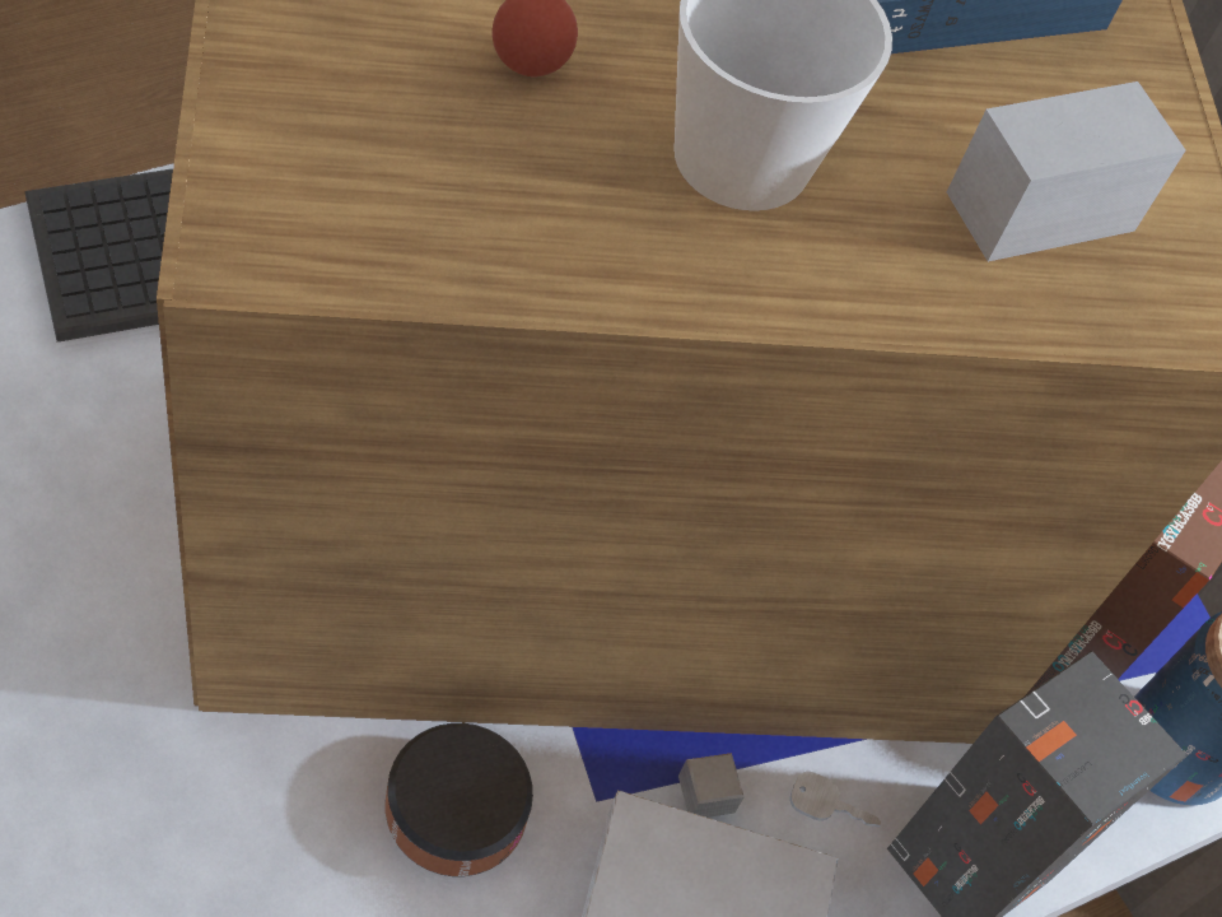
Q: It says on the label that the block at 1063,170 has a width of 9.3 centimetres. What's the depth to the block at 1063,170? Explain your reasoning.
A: True size = 9.3 cm (from the question)
Edge pixels: (1050, 97), (1080, 241)
Size in pixels = sqrt((1080 - 1050)^2 + (241 - 97)^2) = 147 px
Focal length ≈ 1740 px
Distance from the camera = focal length * true size / size in pixels = 1740 * 9.3 / 147 = 110.1 cm
